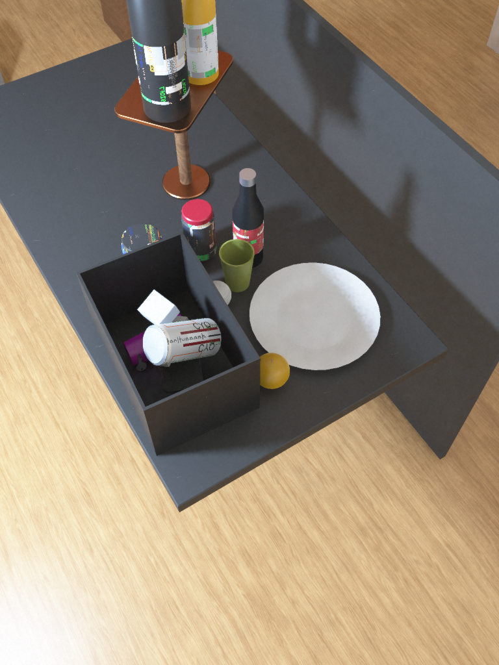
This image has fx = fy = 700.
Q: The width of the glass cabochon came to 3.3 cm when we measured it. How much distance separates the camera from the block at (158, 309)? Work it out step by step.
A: Real size ≈ 5.9 cm
Edges: (145, 299), (172, 321)
Apparent size = √((172 − 145)² + (321 − 299)²) = 35 px
Distance = focal length × real size / apparent size = 700 × 5.9 / 35 = 118.0 cm
